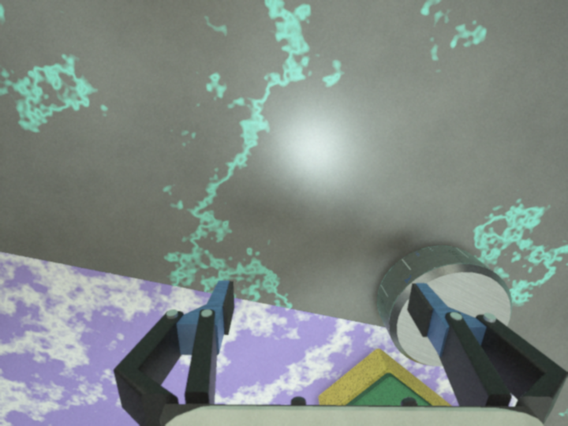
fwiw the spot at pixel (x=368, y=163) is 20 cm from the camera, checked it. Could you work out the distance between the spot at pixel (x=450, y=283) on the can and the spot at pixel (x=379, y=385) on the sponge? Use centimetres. 9.2 cm
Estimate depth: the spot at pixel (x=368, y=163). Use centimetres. Depth: 20 cm.
